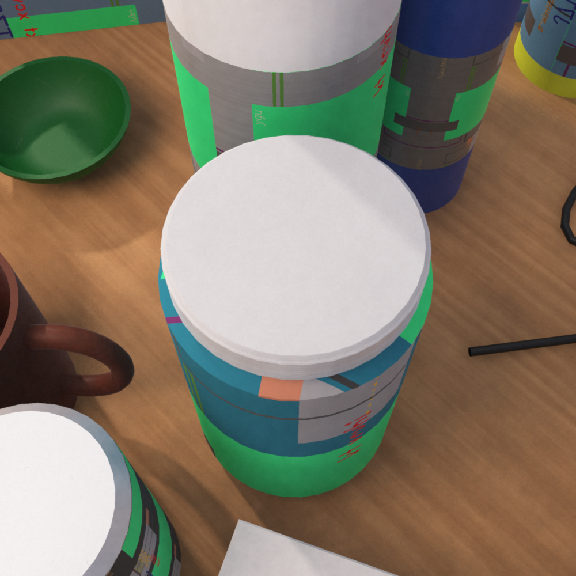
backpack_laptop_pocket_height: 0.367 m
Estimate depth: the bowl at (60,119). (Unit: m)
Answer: 0.438 m.
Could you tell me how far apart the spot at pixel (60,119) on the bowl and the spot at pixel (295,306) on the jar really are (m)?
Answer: It's about 0.283 m.
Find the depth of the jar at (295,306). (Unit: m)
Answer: It's about 0.213 m away.
